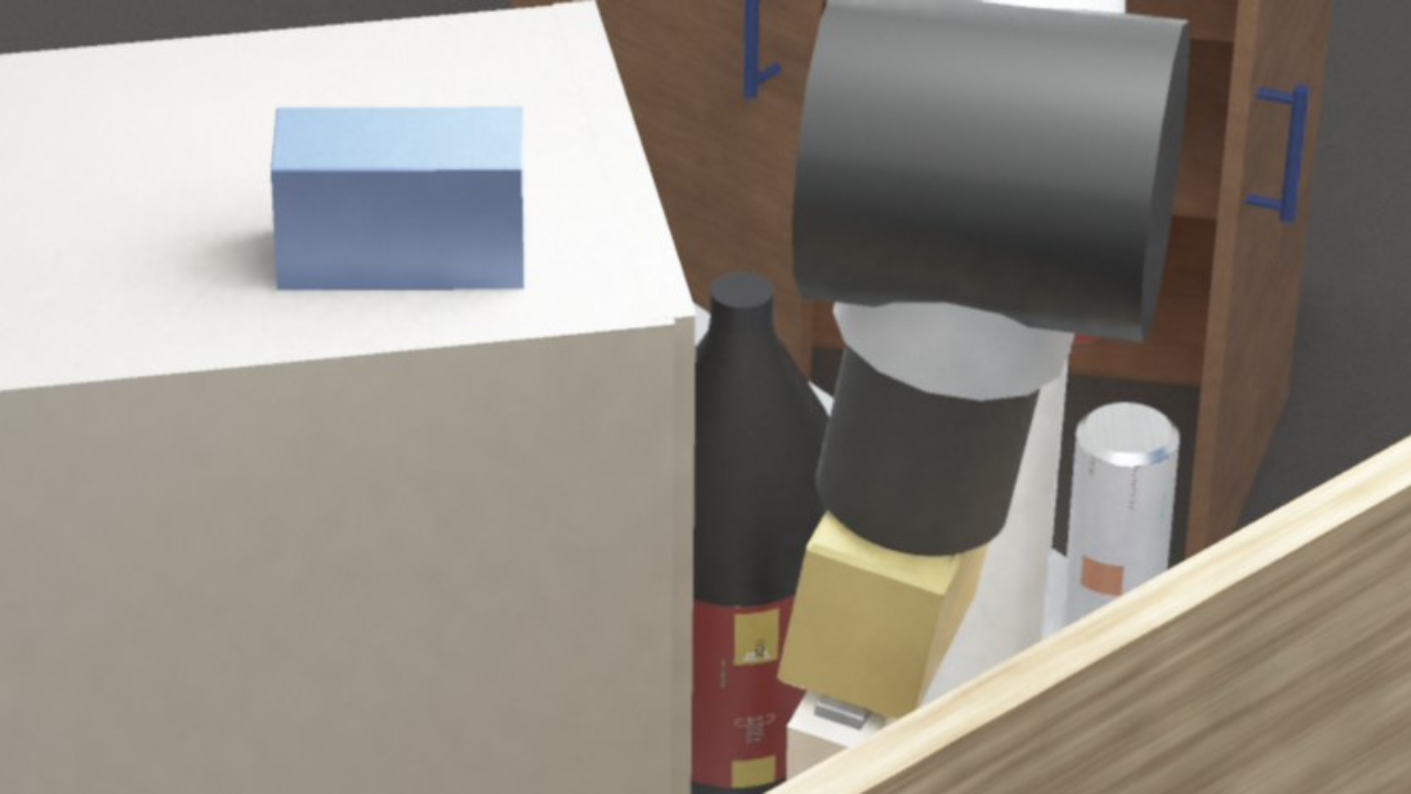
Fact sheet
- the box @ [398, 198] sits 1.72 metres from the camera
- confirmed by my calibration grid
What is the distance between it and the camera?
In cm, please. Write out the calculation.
Distance ≈ 172.0 cm (given)
So the depth is 172.0 cm.
